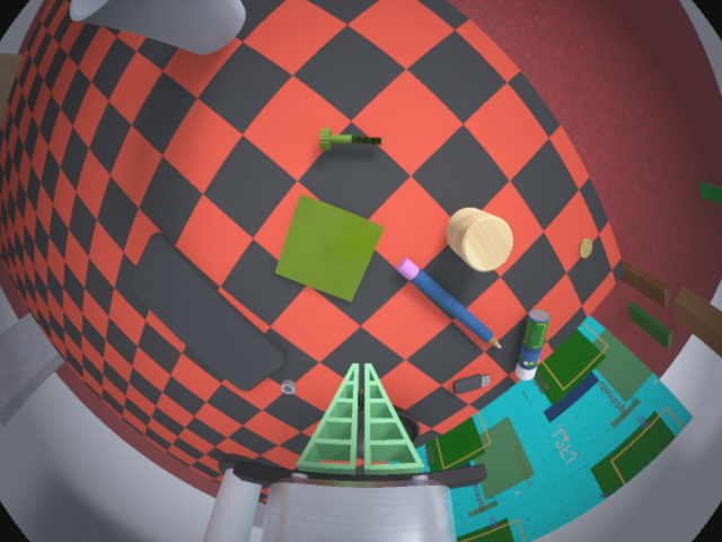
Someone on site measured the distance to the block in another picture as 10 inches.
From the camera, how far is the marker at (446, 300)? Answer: 7.4 inches
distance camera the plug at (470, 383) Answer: 8.8 inches
